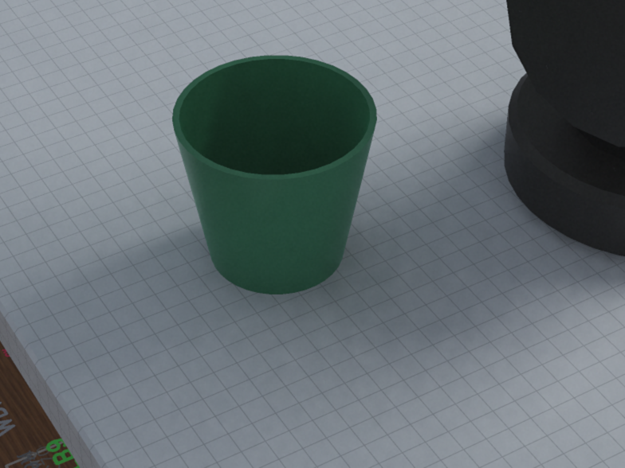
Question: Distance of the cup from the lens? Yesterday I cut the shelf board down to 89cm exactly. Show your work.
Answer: Real span: about 8.0 cm
Opposite edges: (179, 149), (358, 194)
Span in pixels = sqrt((358 - 179)^2 + (194 - 149)^2) = 185 px
Focal length: about 1660 px
Depth = focal length * real span / span in pixels = 1660 * 8.0 / 185 = 71.8 cm
